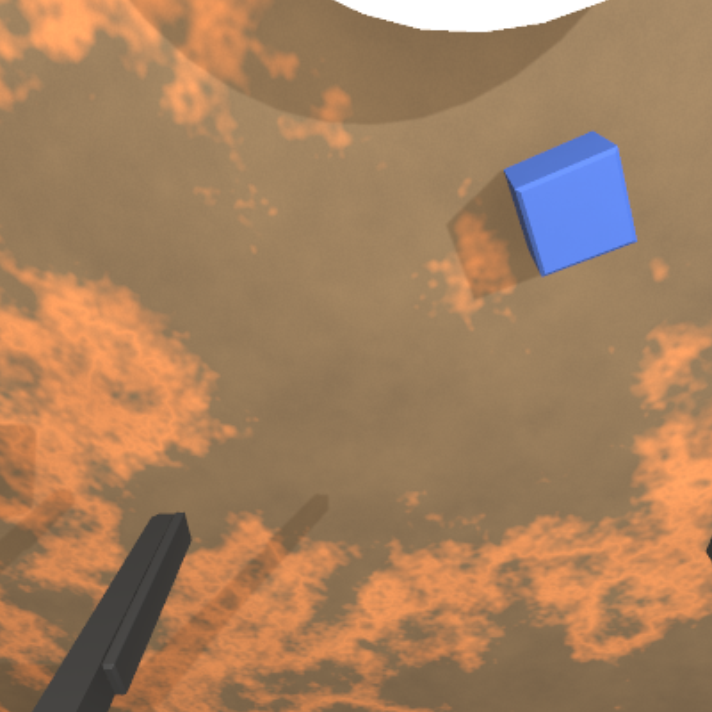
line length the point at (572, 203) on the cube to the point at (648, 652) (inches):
12.3
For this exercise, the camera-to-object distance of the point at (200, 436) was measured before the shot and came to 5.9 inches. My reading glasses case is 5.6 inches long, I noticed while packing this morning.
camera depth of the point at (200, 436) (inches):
5.9
